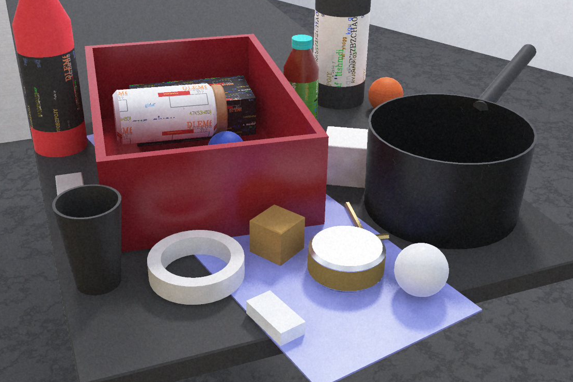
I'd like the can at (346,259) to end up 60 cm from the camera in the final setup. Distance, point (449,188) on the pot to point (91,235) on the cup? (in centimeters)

38.9 cm.

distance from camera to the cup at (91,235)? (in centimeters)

72 cm.

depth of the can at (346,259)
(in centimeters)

76.7 cm.

